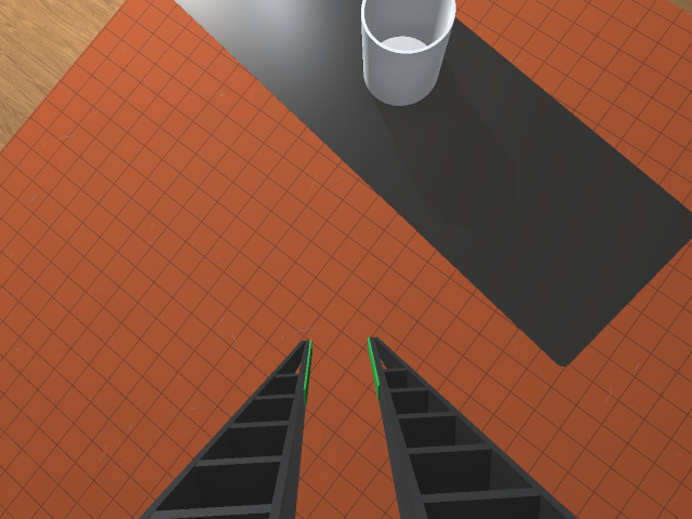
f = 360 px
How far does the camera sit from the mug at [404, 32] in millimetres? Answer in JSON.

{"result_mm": 436}

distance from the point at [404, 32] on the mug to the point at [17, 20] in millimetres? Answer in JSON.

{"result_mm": 2021}

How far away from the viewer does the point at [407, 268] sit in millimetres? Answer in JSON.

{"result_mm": 414}

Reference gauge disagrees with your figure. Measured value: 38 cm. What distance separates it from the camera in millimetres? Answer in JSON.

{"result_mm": 380}

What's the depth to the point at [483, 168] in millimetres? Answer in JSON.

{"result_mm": 385}

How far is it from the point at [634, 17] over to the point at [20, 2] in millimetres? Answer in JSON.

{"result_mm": 2073}

